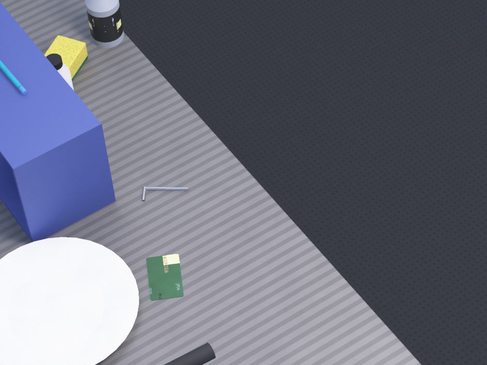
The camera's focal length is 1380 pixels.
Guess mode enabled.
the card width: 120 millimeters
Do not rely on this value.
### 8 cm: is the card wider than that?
no

